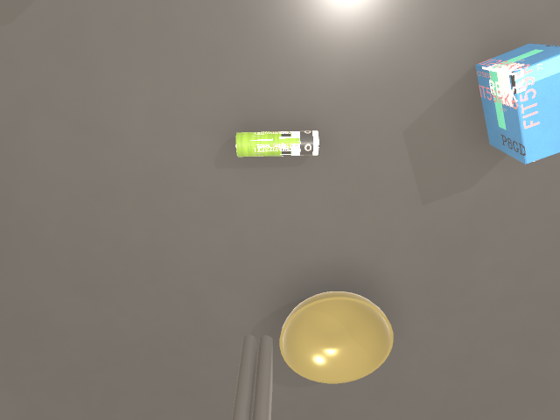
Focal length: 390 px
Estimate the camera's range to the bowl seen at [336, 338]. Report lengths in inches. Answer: 17.4
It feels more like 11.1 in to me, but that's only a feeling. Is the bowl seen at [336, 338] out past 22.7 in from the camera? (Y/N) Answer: N.
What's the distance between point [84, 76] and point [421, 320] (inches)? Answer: 16.2
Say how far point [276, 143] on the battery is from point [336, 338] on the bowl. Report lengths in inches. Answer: 9.4
